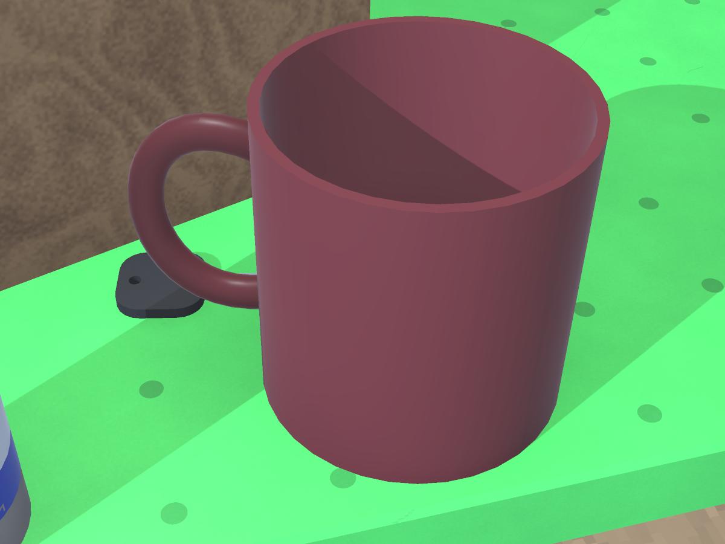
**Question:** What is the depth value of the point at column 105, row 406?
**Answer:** 314 mm

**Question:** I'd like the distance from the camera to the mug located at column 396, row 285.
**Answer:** 250 mm

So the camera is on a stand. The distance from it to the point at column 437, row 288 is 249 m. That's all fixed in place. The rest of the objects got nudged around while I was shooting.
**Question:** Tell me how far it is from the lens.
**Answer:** It looks closer to 249 mm, so I'd double-check that 249 m.

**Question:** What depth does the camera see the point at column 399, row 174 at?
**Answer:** 332 mm

